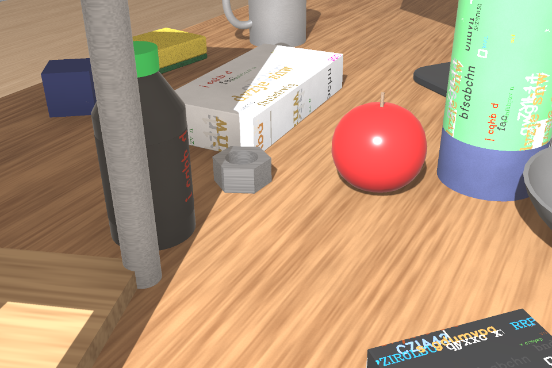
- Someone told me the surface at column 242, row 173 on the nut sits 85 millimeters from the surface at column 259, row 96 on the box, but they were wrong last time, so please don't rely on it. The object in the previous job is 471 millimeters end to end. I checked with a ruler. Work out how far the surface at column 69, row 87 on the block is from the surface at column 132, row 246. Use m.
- 0.29 m
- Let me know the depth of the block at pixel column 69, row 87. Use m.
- 0.575 m
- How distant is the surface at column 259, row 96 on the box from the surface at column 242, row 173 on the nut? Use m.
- 0.106 m
